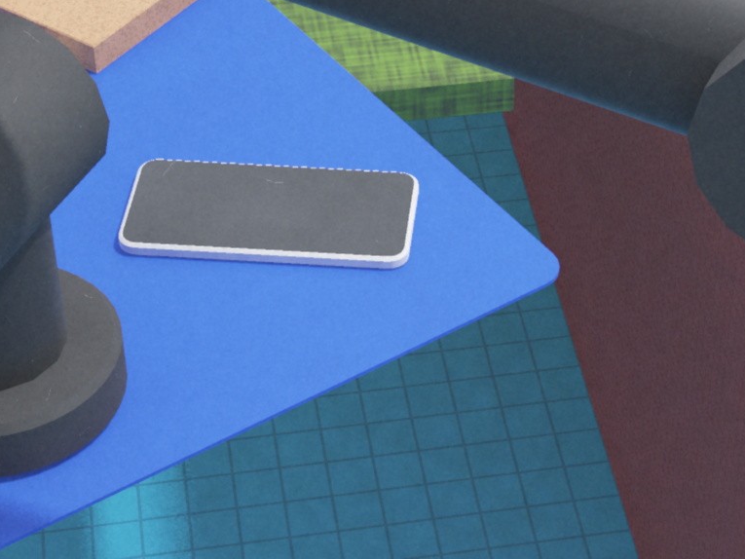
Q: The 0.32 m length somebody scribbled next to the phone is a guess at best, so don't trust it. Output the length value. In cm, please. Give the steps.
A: Depth ≈ 120.2 cm
Edges: (127, 205), (413, 221)
Size in the image = √((413 - 127)² + (221 - 205)²) = 286 px
Focal length ≈ 2220 px
Real size = depth × size in the image / focal length = 120.2 × 286 / 2220 = 15.5 cm
